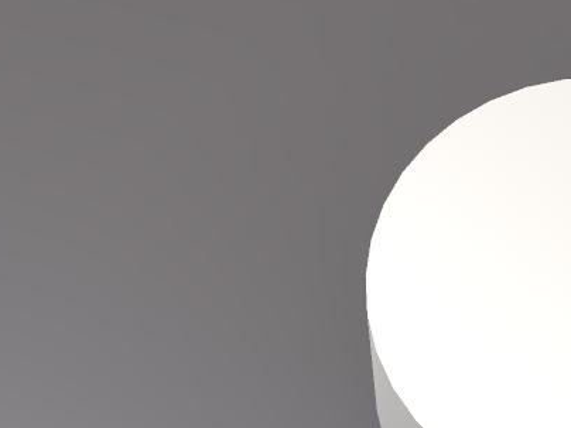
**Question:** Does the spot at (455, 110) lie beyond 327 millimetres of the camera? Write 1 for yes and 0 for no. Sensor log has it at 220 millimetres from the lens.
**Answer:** 0

